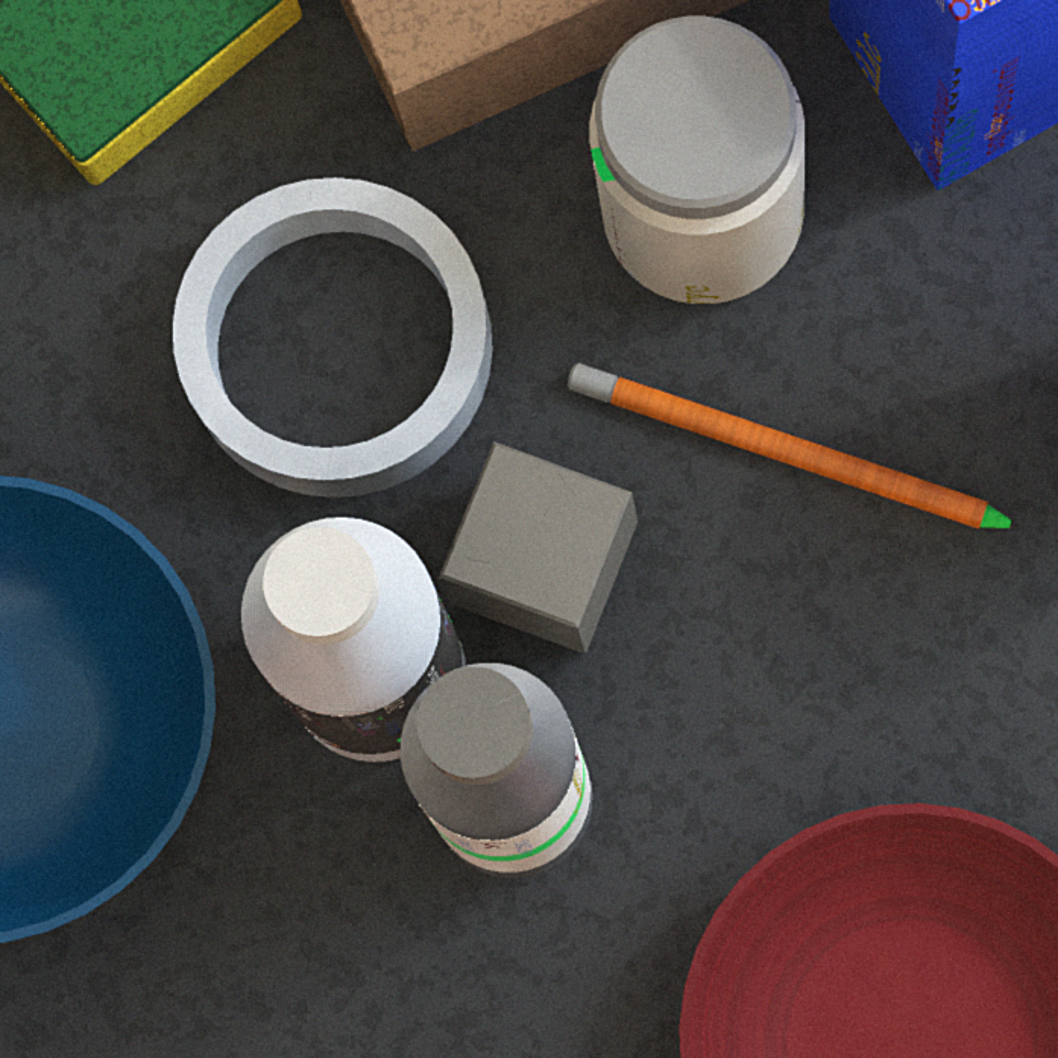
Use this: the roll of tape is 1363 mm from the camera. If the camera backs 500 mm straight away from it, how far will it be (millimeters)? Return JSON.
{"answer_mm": 1863}
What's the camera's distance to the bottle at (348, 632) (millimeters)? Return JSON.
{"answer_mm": 1185}
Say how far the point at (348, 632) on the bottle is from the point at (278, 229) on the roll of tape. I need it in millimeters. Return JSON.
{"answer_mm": 235}
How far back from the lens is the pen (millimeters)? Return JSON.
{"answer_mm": 1358}
